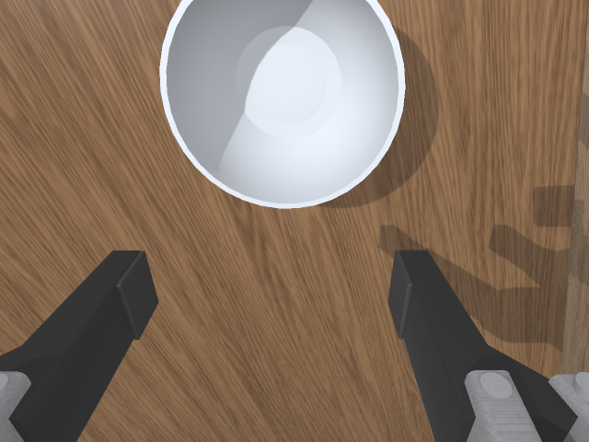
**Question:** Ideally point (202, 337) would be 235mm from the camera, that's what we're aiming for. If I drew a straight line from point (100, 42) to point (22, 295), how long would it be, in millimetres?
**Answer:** 221

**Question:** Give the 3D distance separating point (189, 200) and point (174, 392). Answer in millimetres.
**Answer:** 218

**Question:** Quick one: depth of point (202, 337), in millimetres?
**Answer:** 317

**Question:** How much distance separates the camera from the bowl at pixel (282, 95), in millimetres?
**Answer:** 208

